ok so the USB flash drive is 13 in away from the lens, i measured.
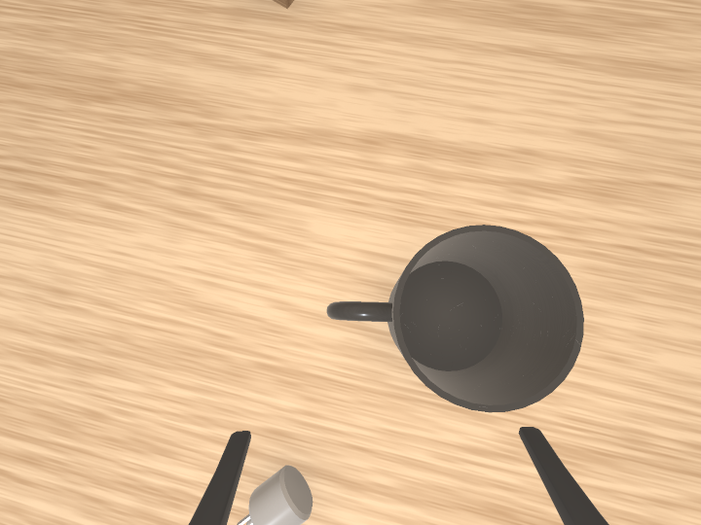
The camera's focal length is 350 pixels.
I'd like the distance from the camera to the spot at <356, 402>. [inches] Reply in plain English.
10 in from the camera.

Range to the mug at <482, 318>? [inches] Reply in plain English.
Maybe 10 in.

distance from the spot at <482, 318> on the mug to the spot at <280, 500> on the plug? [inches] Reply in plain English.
roughly 7 in

